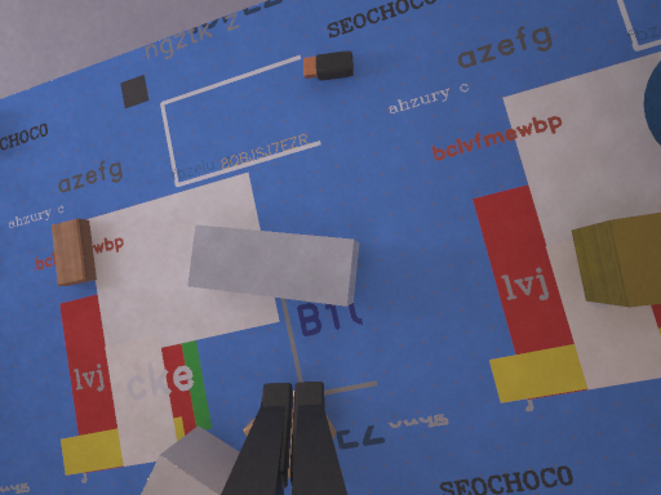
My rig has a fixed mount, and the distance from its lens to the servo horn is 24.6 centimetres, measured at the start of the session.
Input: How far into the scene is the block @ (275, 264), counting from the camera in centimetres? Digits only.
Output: 22.9
